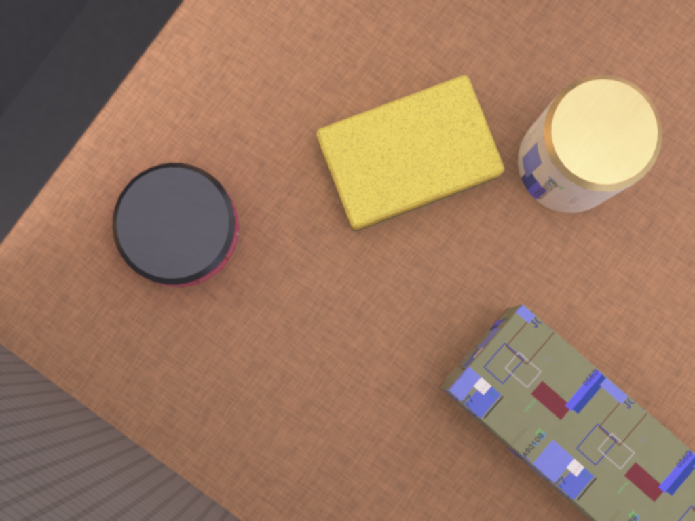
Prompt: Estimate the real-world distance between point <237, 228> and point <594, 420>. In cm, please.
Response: approximately 27.5 cm

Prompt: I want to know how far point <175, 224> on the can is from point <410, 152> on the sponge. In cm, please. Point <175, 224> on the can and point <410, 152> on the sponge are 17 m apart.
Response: About 17 cm, going by the photo. Is 17 m a typo?

